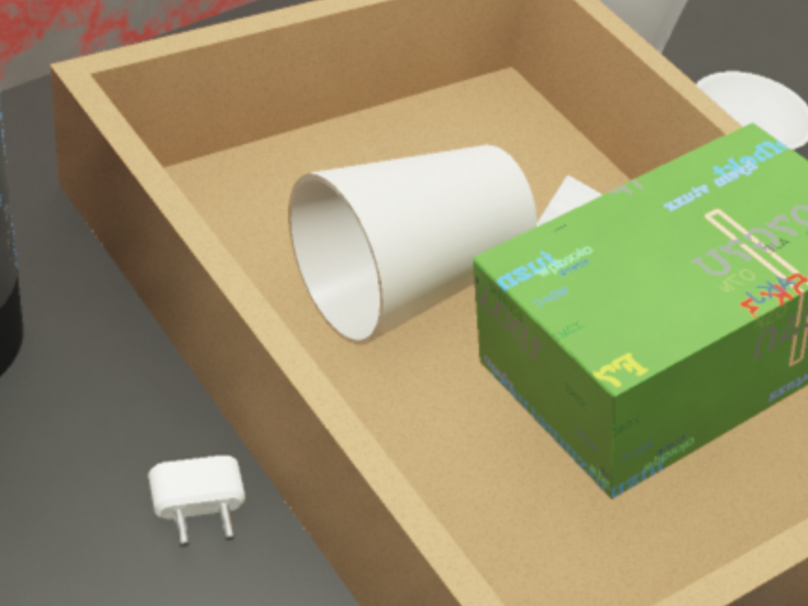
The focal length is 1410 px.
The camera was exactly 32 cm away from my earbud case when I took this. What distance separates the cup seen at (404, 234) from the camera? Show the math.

Actual span ≈ 11.9 cm
Opposite edges: (301, 278), (512, 160)
Apparent span = √((512 − 301)² + (278 − 160)²) = 242 px
Depth = focal length × actual span / apparent span = 1410 × 11.9 / 242 = 69.3 cm
